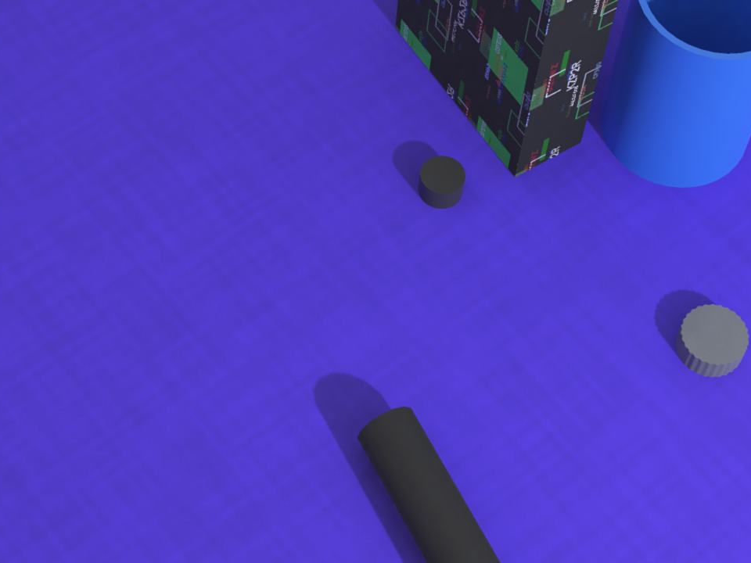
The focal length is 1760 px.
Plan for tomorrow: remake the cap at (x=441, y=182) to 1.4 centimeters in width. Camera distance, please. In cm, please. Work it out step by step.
Actual size ≈ 1.9 cm
Opposite edges: (420, 179), (463, 185)
Apparent size = √((463 - 420)² + (185 - 179)²) = 43 px
Depth = focal length × actual size / apparent size = 1760 × 1.9 / 43 = 77.8 cm
